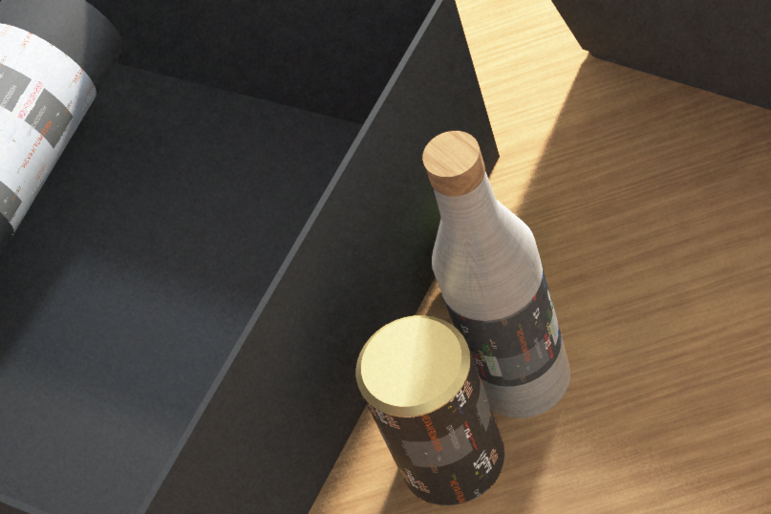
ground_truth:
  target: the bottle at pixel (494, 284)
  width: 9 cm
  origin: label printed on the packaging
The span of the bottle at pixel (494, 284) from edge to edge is 9 cm.
